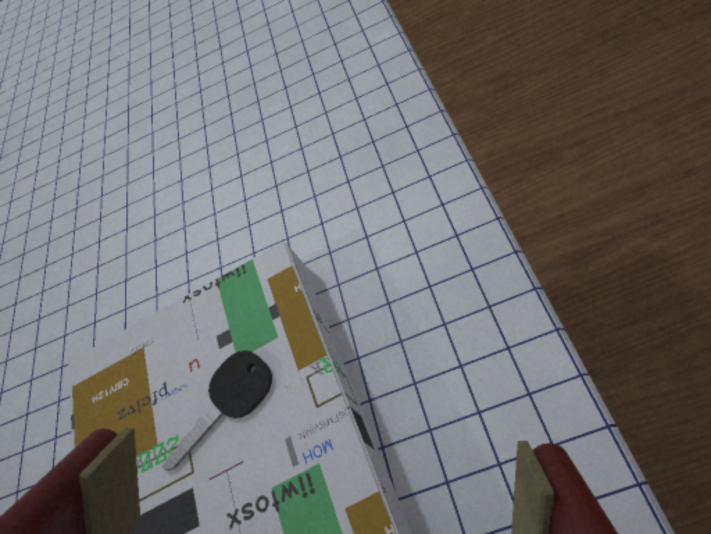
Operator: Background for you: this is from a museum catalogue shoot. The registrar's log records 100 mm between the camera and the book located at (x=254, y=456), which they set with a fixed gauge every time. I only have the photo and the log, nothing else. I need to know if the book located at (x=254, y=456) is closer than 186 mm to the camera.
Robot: Yes.
